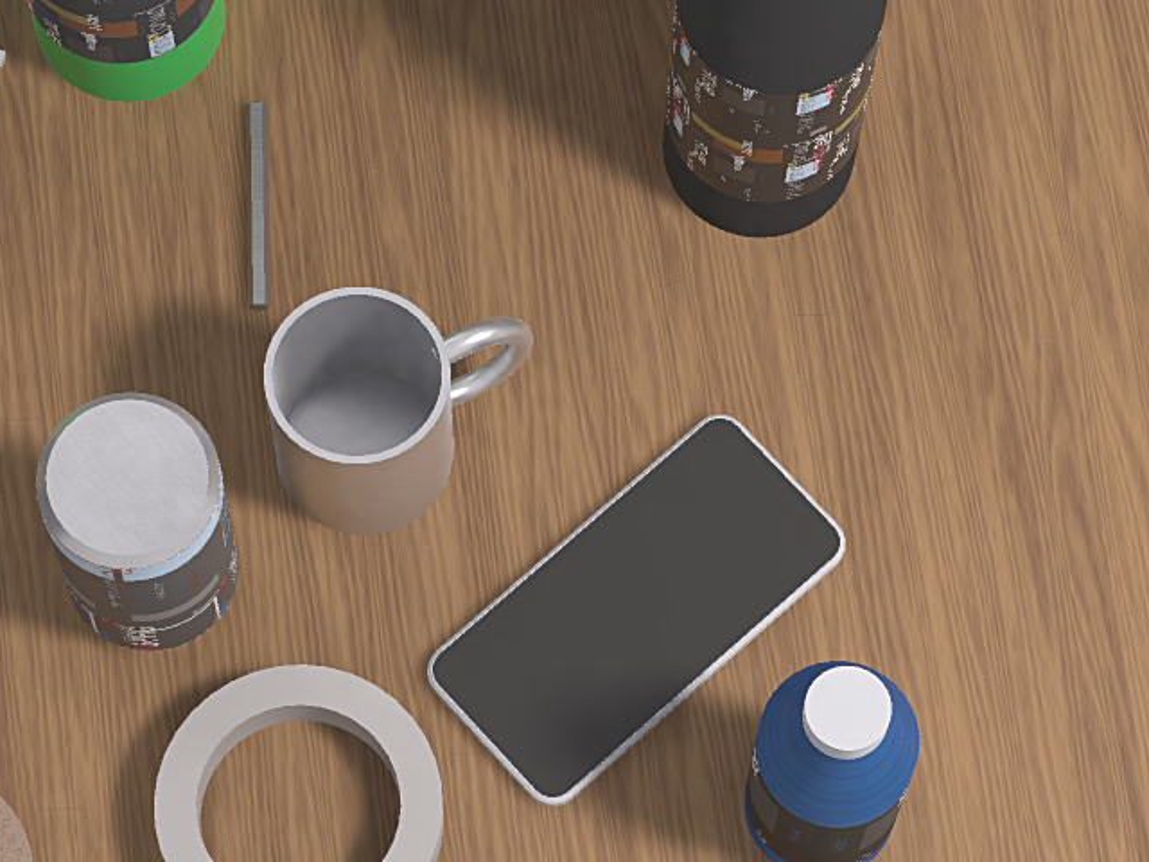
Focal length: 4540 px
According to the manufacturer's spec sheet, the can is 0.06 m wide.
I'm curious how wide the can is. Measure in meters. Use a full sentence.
In reality, the can is 0.06 m wide.
